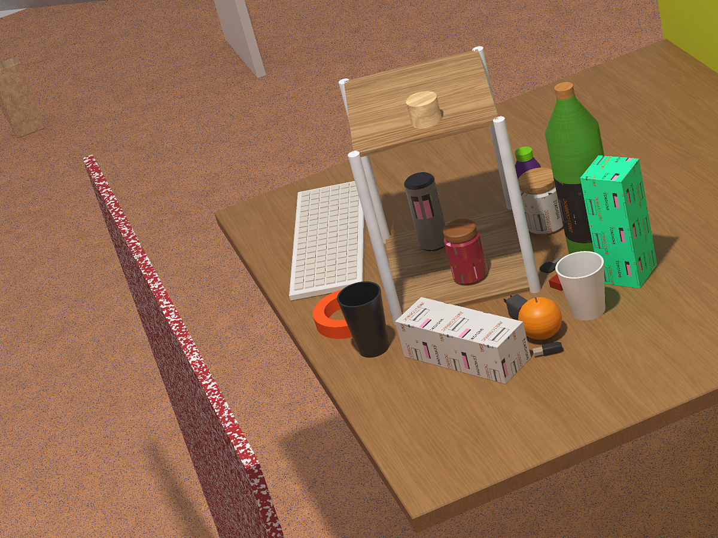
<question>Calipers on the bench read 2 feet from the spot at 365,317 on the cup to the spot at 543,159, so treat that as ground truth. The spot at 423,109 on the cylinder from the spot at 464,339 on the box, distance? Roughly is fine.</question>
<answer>1 foot.</answer>
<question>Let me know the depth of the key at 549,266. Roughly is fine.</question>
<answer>9 feet.</answer>
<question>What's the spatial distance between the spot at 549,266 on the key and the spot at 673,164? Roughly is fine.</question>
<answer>1 foot.</answer>
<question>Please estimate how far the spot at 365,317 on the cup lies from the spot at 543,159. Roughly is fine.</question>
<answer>2 feet.</answer>
